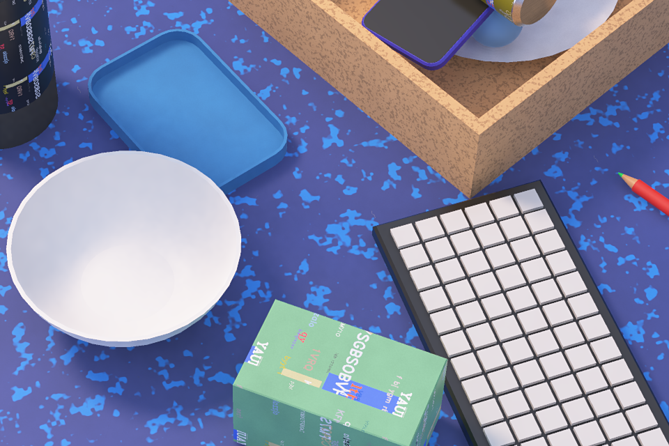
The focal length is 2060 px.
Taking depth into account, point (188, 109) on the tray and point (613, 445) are 0.41 m apart.
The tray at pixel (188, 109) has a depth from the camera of 1.53 m.
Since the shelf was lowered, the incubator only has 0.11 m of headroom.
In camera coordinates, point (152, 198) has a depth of 1.46 m.
